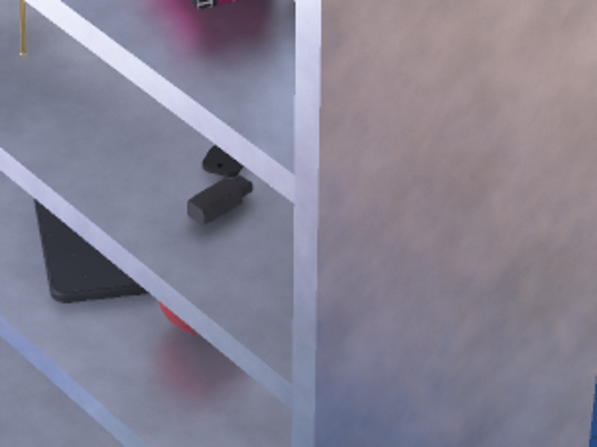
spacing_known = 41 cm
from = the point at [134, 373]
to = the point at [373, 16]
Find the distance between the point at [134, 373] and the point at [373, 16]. 41 cm
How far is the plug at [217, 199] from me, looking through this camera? 145 cm
